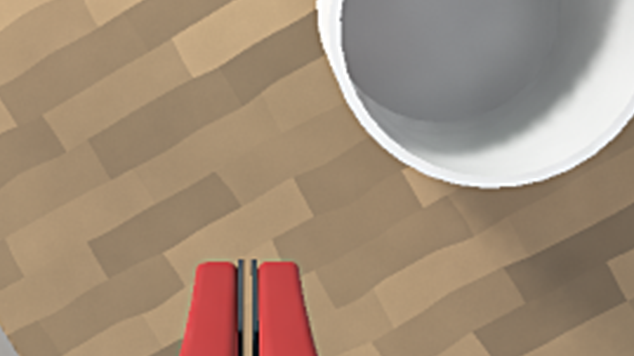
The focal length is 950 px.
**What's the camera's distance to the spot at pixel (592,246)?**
369 millimetres

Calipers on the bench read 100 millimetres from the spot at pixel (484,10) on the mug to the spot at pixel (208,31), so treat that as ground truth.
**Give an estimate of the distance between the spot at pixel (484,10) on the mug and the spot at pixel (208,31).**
100 millimetres

